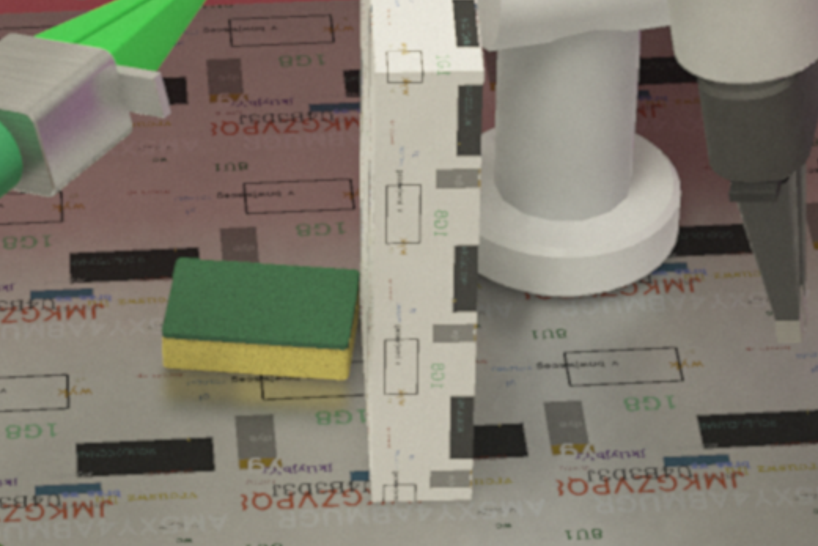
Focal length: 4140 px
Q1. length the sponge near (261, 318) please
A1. 0.11m

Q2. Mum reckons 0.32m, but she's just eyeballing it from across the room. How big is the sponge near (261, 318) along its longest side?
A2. 0.11m

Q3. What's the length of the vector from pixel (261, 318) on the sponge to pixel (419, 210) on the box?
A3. 0.23m

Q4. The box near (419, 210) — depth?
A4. 2.1m

